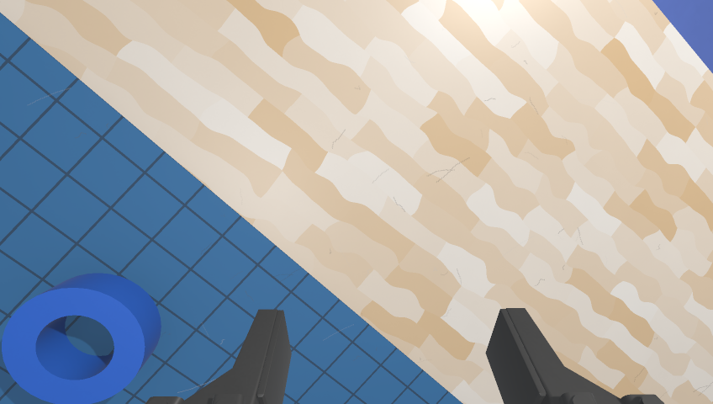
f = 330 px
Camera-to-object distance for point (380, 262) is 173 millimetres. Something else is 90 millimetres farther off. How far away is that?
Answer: 263 millimetres.
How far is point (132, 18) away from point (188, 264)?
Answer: 110 millimetres.
